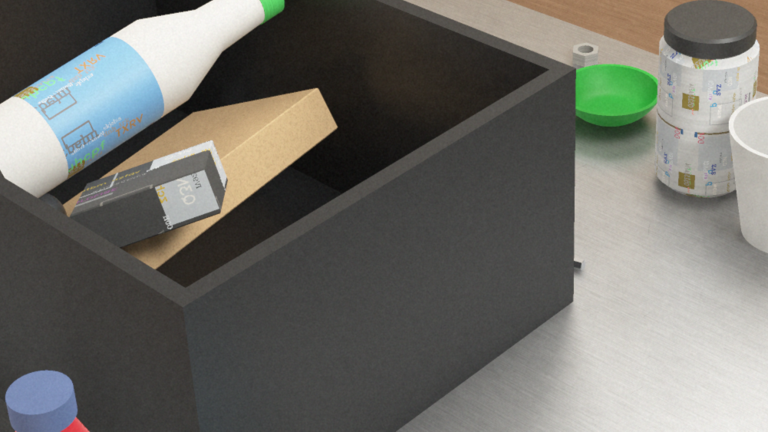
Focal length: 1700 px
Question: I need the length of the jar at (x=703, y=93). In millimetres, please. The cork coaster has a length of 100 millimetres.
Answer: The overall length of the jar at (x=703, y=93) works out to 134 millimetres.

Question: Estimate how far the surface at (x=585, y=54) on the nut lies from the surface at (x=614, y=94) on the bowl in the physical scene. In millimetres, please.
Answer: Measured point to point, the surface at (x=614, y=94) on the bowl and the surface at (x=585, y=54) on the nut are 56 millimetres apart.

